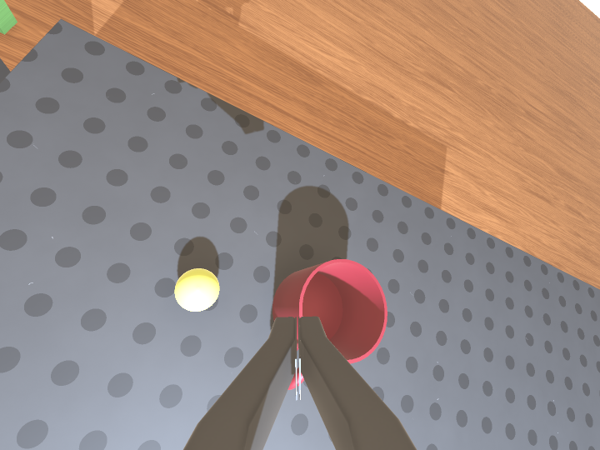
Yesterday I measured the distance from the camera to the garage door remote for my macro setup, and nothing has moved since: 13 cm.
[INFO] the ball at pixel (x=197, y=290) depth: 24 cm
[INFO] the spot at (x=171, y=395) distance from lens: 25 cm
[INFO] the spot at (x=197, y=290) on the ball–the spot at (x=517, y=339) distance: 47 cm
